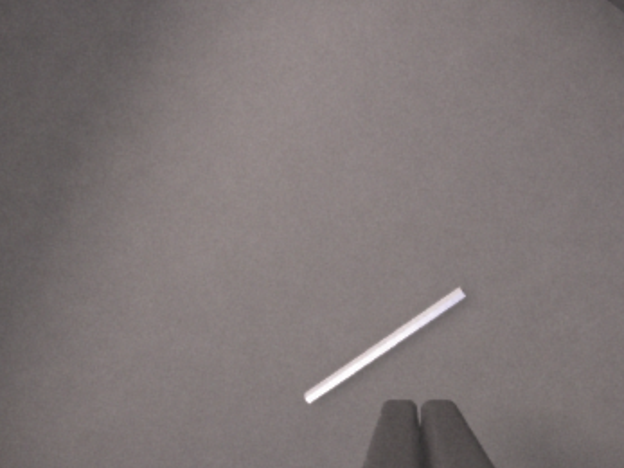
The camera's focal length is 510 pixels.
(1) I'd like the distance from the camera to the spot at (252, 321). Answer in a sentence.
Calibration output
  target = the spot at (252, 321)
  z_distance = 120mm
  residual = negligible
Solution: The spot at (252, 321) sits 120mm from the camera.
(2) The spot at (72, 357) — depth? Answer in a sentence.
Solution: The camera sees the spot at (72, 357) at a depth of 127mm.
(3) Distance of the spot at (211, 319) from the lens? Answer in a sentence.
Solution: The spot at (211, 319) has a depth from the camera of 121mm.
